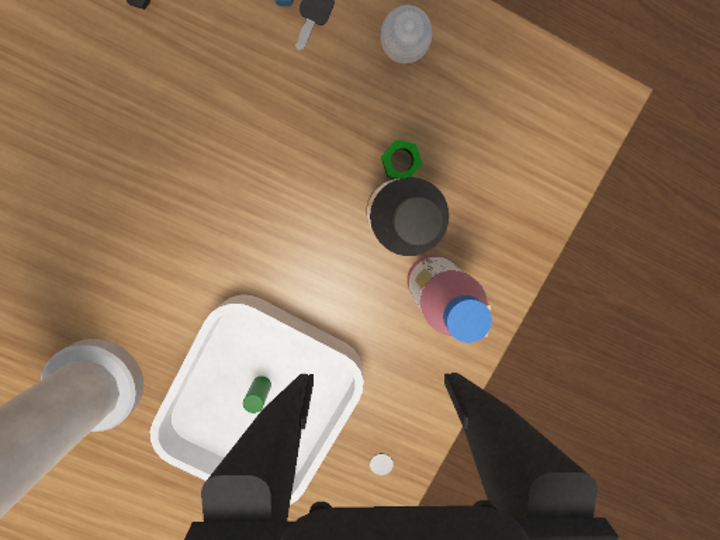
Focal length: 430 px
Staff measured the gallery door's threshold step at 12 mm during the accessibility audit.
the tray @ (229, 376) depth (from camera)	429 mm
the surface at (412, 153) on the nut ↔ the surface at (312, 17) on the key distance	144 mm
